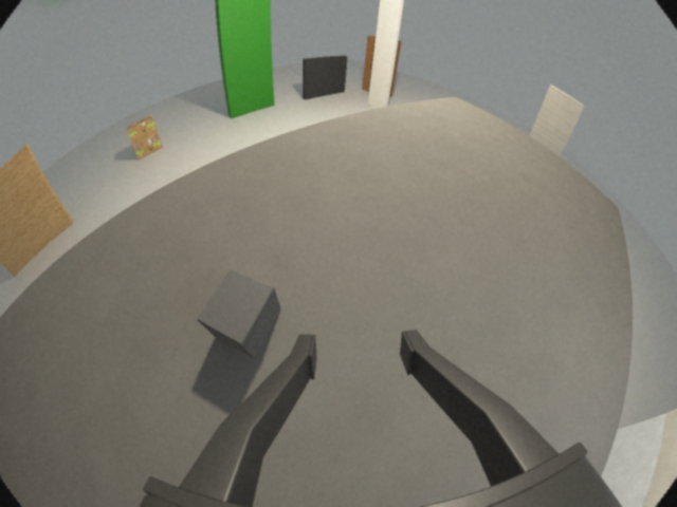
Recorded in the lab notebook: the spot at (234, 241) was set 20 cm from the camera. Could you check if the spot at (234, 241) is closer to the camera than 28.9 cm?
Yes.
